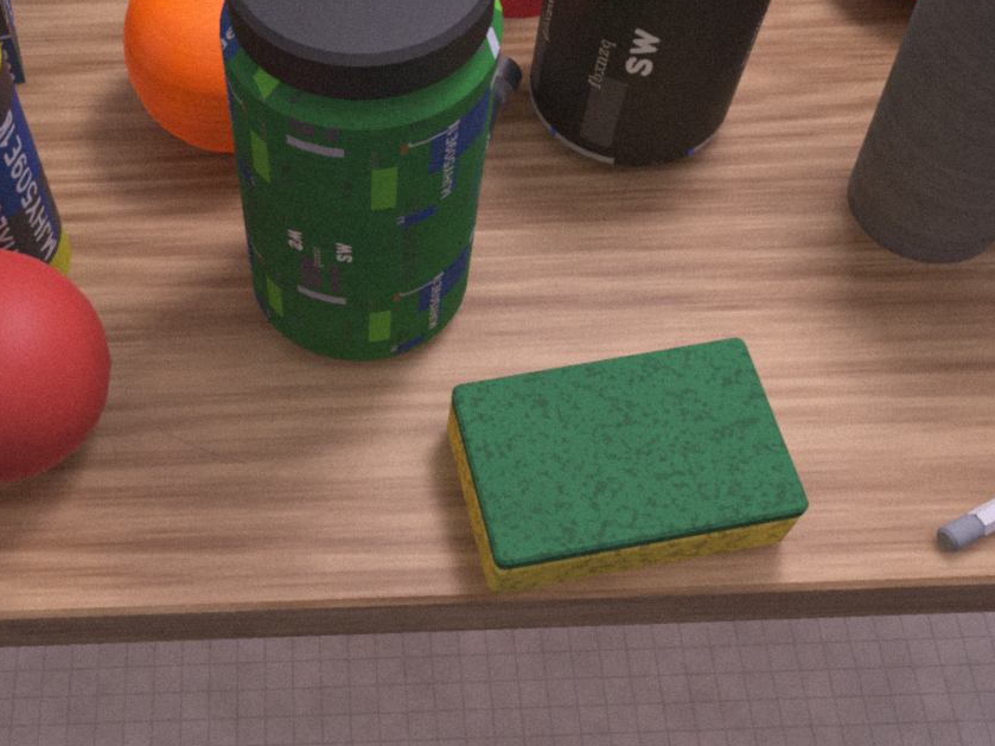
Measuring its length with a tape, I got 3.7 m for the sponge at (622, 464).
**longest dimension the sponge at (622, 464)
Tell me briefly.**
About 3.7 inches, going by the photo. Is 3.7 m a typo?

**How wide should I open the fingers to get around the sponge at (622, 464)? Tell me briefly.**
Around 2.5 inches across.

